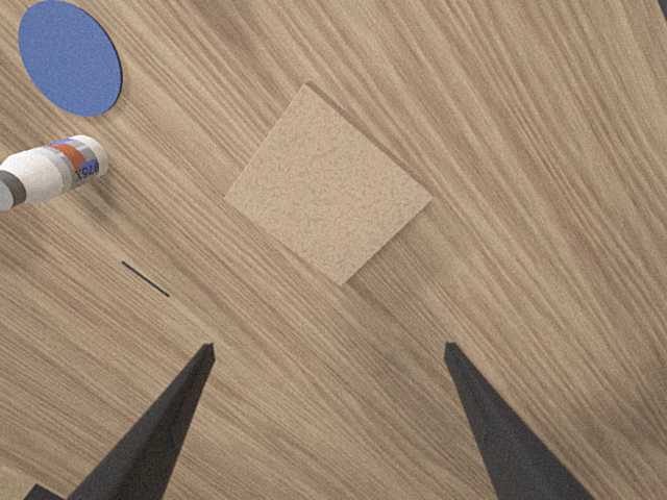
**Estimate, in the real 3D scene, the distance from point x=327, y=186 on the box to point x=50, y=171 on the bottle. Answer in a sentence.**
The segment joining point x=327, y=186 on the box and point x=50, y=171 on the bottle has a length of 0.237 m.

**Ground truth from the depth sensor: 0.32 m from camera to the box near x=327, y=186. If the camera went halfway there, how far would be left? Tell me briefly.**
That would be 0.16 m.

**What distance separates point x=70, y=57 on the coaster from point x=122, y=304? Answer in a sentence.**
Going straight from point x=70, y=57 on the coaster to point x=122, y=304 covers 0.272 m.

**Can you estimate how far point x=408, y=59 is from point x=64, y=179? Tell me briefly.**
The 3D distance between point x=64, y=179 and point x=408, y=59 comes to 0.301 m.

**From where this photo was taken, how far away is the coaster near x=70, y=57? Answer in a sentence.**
The coaster near x=70, y=57 has a depth from the camera of 0.316 m.

